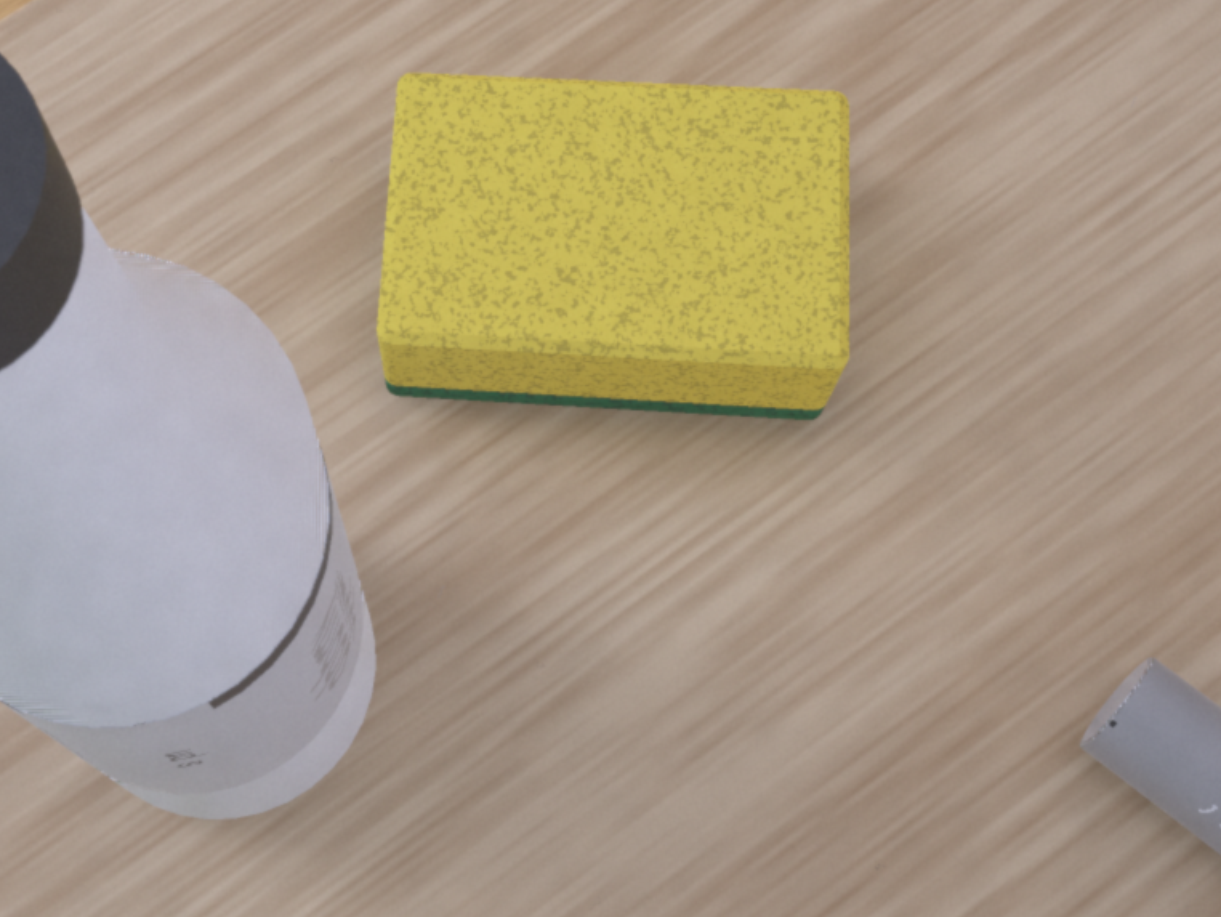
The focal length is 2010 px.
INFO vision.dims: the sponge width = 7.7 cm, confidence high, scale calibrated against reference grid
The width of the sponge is 7.7 cm.
